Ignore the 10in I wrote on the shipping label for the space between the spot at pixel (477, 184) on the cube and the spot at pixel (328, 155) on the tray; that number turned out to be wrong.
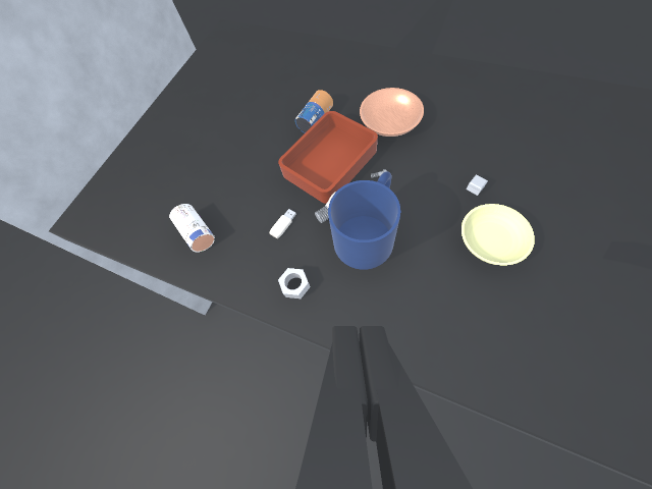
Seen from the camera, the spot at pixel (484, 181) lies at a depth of 16in.
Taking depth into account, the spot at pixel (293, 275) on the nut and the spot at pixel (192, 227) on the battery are 5.7in apart.
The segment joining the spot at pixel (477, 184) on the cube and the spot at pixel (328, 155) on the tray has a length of 8.2in.
